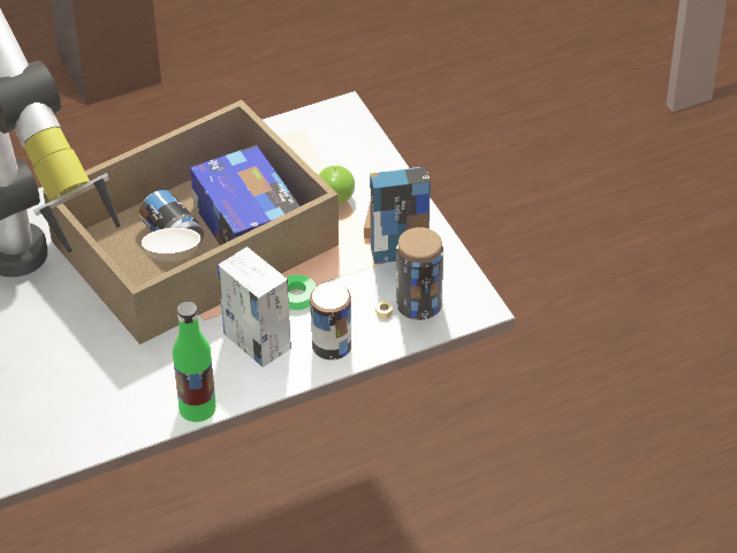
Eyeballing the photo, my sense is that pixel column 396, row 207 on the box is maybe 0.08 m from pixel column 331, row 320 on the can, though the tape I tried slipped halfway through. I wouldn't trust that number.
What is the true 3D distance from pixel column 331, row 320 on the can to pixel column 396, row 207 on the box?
0.25 m.

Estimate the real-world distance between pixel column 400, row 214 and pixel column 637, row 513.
1.05 m.

